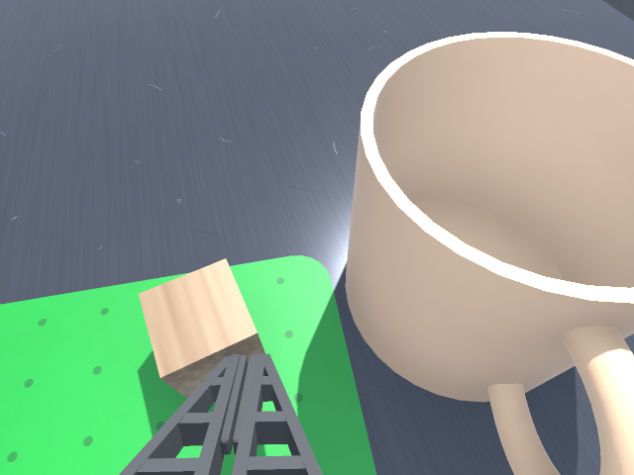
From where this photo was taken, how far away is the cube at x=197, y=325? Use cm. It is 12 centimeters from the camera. 12cm
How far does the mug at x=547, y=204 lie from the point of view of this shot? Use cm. 15.4cm
